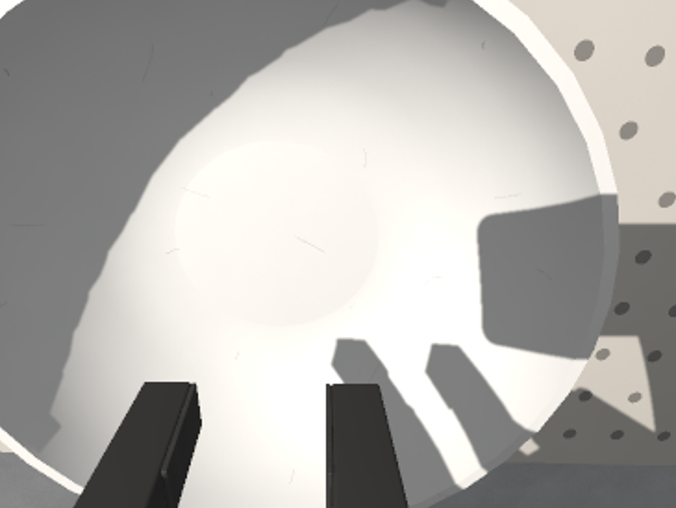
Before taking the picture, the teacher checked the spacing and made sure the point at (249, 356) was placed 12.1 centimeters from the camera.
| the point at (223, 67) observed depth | 8.8 centimeters |
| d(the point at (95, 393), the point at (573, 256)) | 9.8 centimeters |
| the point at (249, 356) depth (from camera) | 12.1 centimeters |
